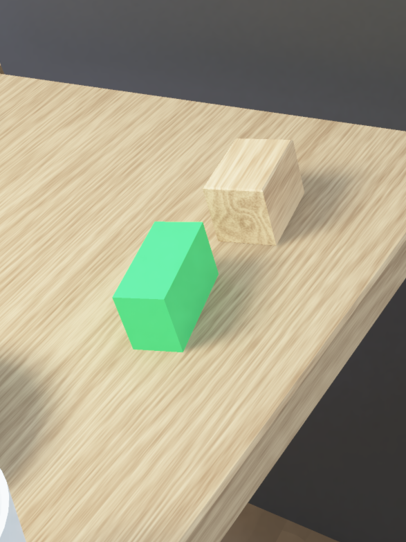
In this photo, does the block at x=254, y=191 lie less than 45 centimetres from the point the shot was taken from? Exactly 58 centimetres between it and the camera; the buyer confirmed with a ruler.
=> no
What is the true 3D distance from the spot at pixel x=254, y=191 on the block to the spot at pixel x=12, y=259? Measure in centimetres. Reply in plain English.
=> The spot at pixel x=254, y=191 on the block and the spot at pixel x=12, y=259 are 19.3 centimetres apart.
